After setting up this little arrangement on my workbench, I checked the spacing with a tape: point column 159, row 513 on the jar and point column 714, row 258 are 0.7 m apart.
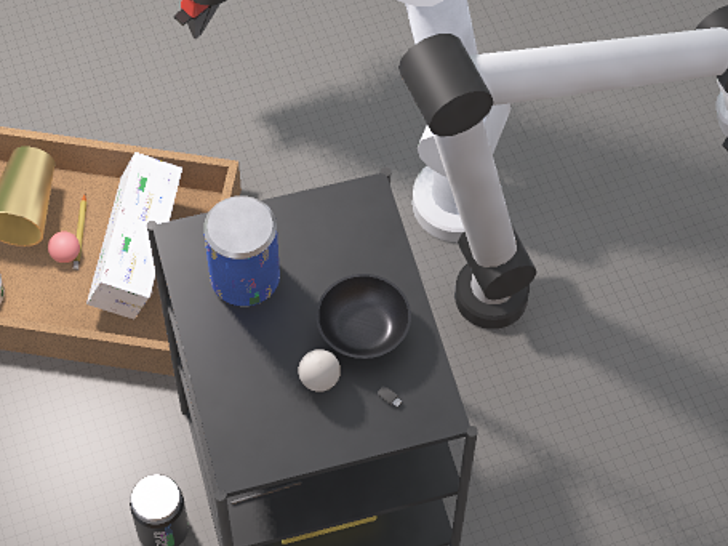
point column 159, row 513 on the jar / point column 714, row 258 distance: 0.7 m
